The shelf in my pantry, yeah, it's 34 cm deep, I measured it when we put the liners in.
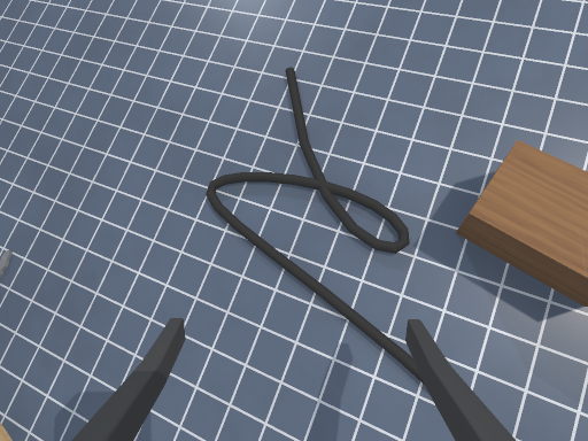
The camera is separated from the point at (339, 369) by 22 cm.
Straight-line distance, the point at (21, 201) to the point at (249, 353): 22.4 cm.
